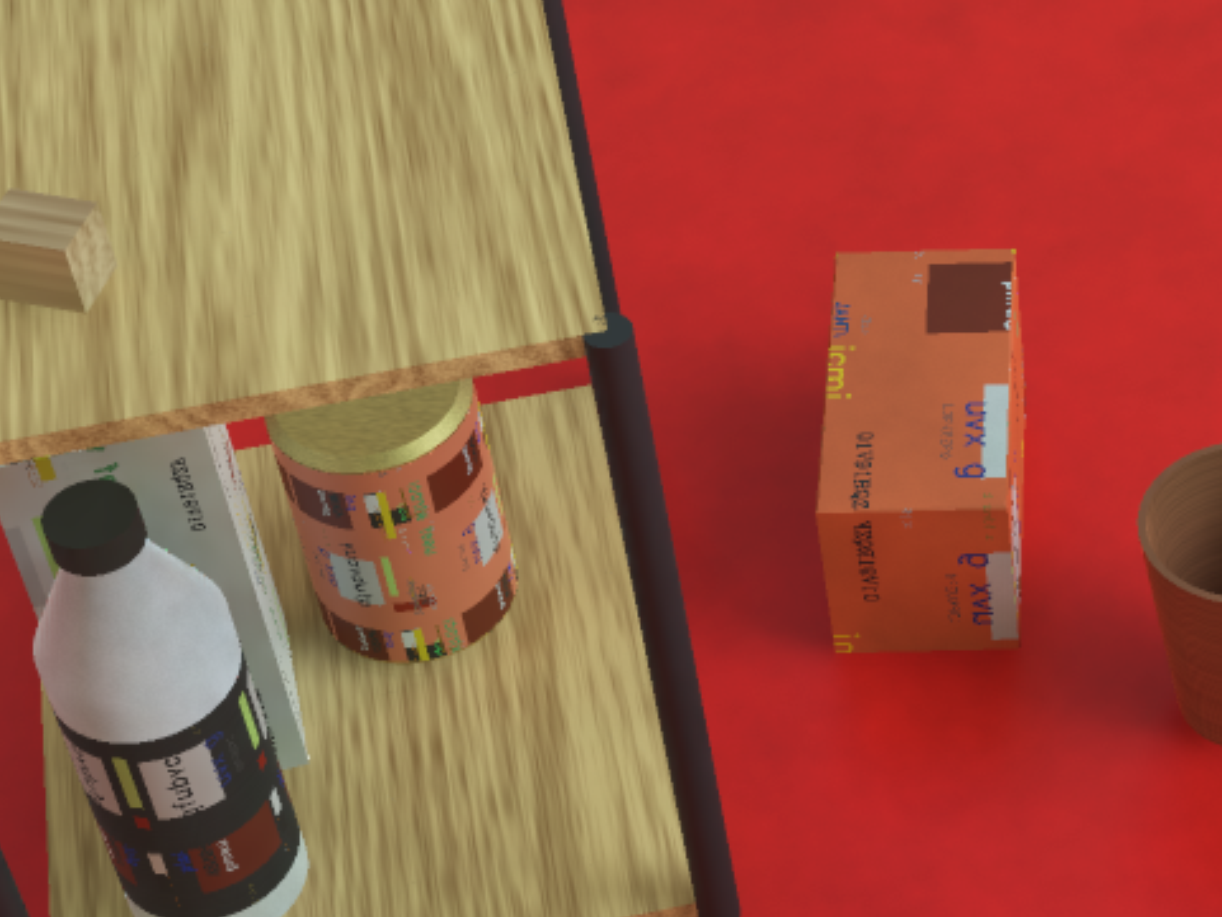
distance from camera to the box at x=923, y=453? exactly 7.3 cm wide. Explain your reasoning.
Actual size: about 7.3 cm (from the question)
Endpoints: (823, 448), (1023, 453)
Apparent size = sqrt((1023 - 823)^2 + (453 - 448)^2) = 200 px
Focal length: about 3620 px
Depth = focal length * actual size / apparent size = 3620 * 7.3 / 200 = 132.1 cm
